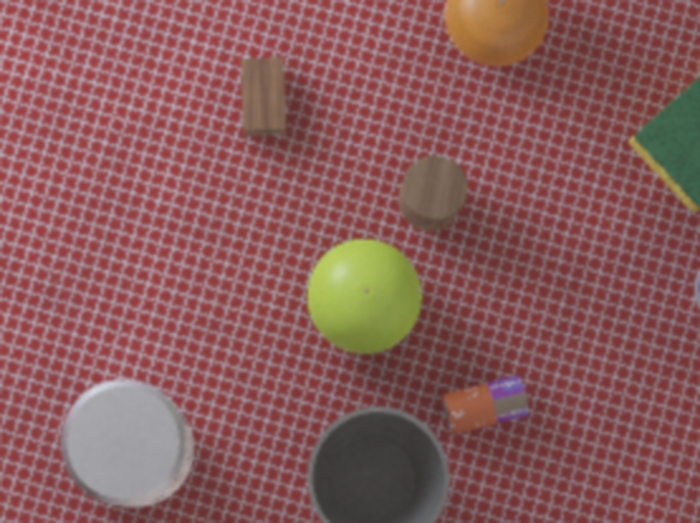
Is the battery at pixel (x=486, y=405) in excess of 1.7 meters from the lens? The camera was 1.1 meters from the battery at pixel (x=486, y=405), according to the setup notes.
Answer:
nope
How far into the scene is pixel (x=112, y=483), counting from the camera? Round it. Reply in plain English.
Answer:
Pixel (x=112, y=483) has a depth from the camera of 1 meter.
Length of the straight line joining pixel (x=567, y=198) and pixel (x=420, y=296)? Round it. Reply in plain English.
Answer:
The straight-line distance between pixel (x=567, y=198) and pixel (x=420, y=296) is 0.1 meters.
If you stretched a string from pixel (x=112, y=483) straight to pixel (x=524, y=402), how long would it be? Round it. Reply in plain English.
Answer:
From pixel (x=112, y=483) to pixel (x=524, y=402) it is 0.2 meters.
